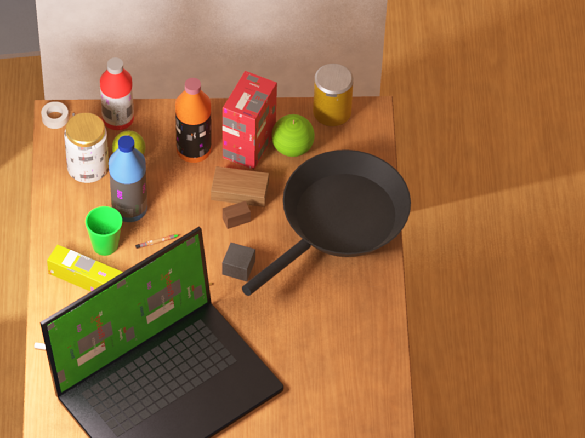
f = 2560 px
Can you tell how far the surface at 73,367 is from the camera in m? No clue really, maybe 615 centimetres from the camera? 4.53 m
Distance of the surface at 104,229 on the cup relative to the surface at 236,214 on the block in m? 0.25 m
